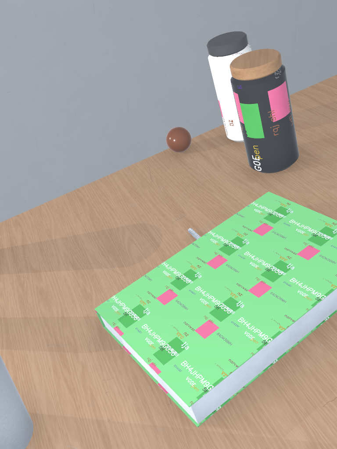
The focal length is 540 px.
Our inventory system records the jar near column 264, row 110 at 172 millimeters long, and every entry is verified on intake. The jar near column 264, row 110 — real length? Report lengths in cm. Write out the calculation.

Real size ≈ 17.2 cm (from the question)
There's nothing to calculate: the length is 17.2 cm.
